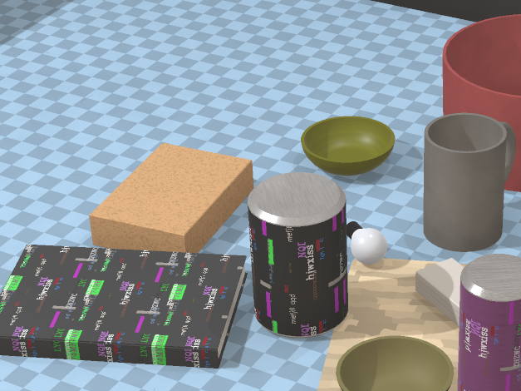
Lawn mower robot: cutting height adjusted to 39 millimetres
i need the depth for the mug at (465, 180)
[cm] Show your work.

Real size ≈ 11.5 cm
Opposite edges: (468, 251), (470, 113)
Size in the image = √((470 - 468)² + (251 - 113)²) = 138 px
Focal length ≈ 1540 px
Depth = focal length · real size / size in the image = 1540 · 11.5 / 138 = 128.3 cm
